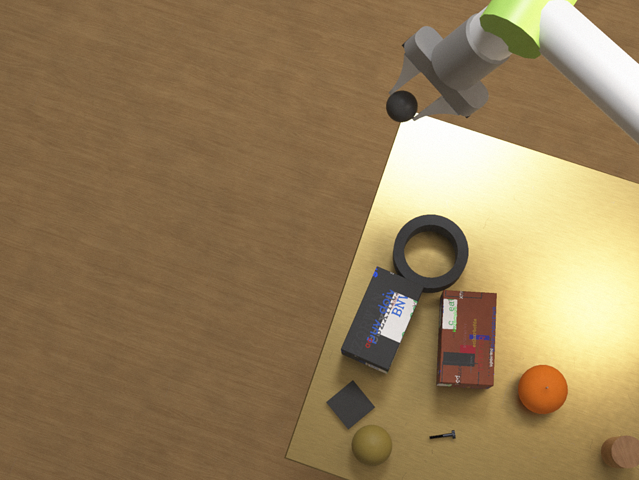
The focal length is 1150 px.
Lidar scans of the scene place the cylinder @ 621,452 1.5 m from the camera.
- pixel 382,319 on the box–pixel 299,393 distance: 1 m.
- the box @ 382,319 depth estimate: 1.5 m.
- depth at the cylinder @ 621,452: 1.5 m.
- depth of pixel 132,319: 2.5 m.
